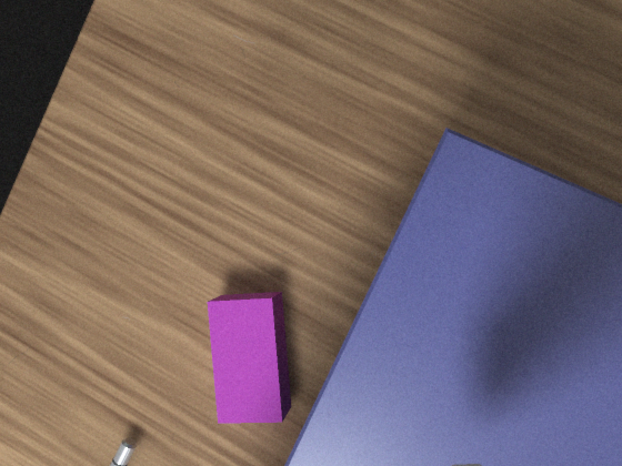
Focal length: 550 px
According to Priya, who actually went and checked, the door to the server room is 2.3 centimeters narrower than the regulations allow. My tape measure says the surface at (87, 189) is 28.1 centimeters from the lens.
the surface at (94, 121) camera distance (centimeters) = 27.9
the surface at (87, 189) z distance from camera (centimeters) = 28.1
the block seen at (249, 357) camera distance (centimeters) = 24.9
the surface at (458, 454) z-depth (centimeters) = 13.9
